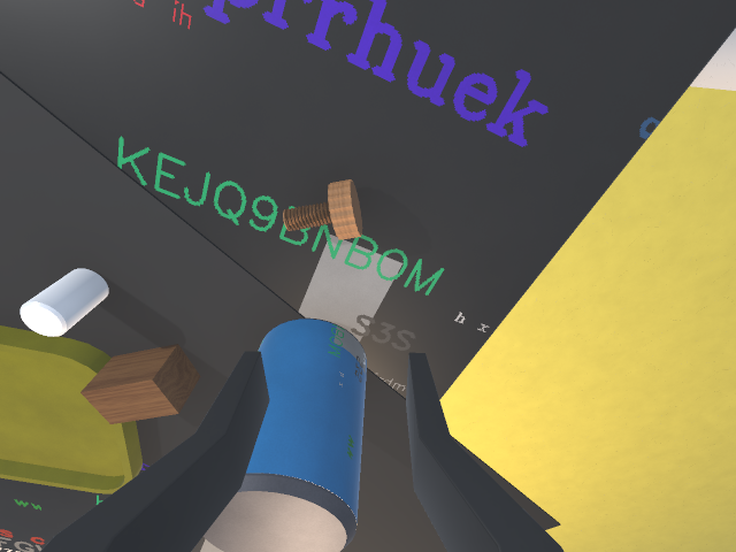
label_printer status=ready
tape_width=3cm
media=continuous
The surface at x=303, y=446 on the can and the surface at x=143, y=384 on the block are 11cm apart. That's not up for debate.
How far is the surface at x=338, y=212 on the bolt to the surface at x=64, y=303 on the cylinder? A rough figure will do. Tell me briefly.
I get 13cm.
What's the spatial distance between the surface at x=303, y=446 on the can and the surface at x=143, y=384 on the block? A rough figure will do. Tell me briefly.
Straight line: 11cm.
